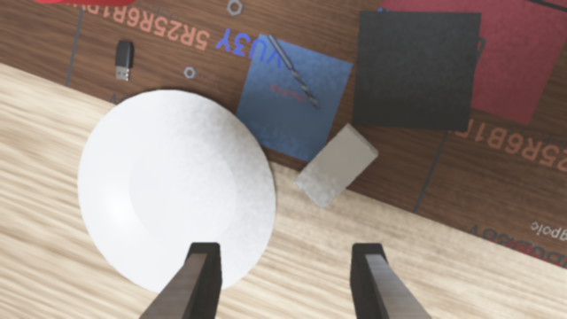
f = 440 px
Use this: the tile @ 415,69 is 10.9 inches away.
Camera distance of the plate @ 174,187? 12.7 inches.
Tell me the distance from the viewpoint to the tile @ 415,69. 10.9 inches.
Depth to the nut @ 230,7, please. 11.5 inches.
